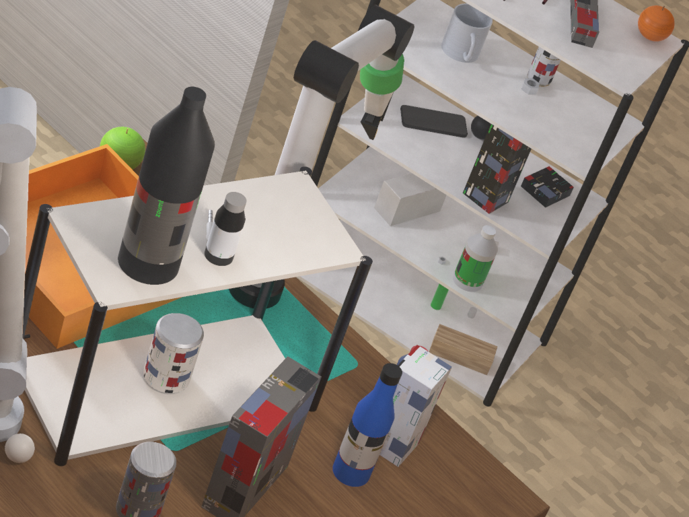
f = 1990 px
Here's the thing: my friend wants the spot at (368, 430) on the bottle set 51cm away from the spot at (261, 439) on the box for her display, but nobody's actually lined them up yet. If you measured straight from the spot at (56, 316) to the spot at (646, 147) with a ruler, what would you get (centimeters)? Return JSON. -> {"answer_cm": 254}
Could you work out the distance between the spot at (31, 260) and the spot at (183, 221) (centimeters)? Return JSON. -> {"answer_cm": 30}
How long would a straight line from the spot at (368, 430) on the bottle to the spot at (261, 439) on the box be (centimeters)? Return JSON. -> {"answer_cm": 22}
